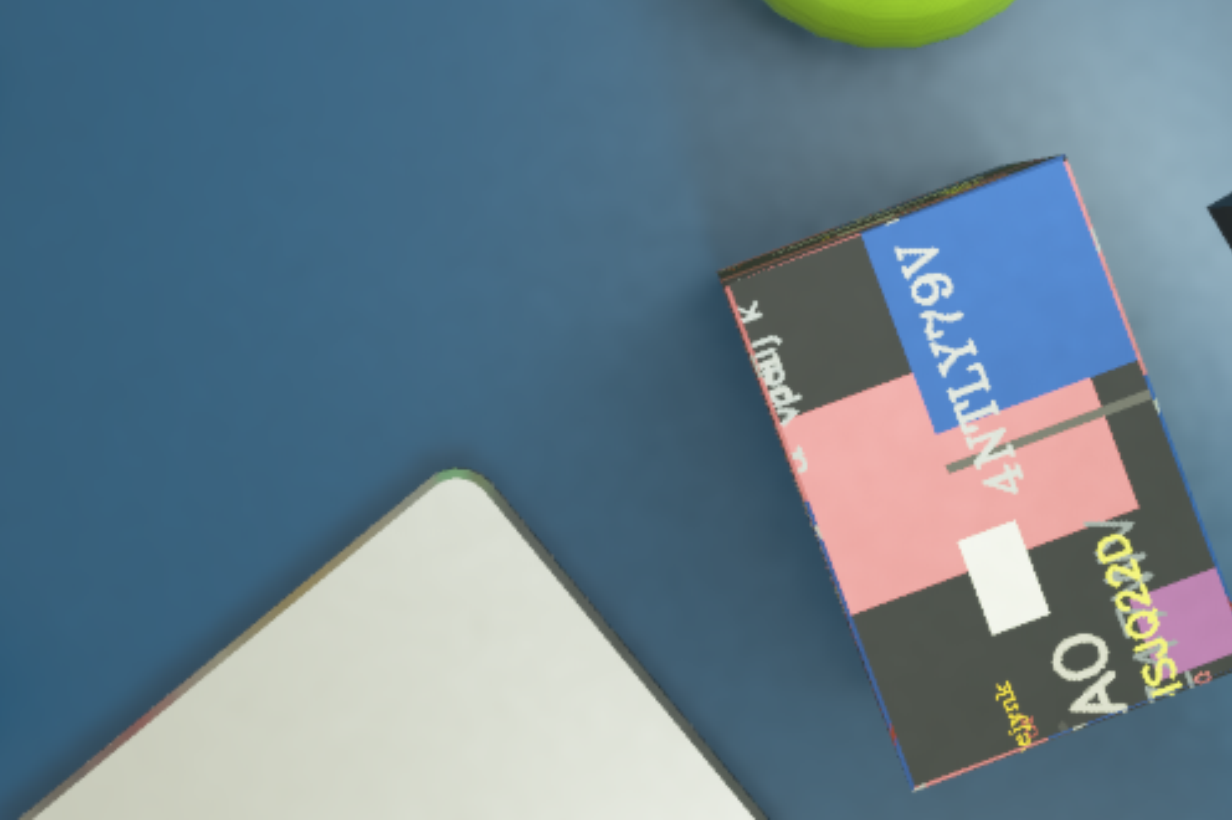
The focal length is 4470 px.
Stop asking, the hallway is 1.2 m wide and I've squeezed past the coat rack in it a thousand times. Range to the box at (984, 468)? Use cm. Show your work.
True size ≈ 6.7 cm
Opposite edges: (815, 531), (1155, 404)
Size in pixels = sqrt((1155 - 815)^2 + (531 - 404)^2) = 363 px
Distance from the camera = focal length * true size / size in pixels = 4470 * 6.7 / 363 = 82.5 cm
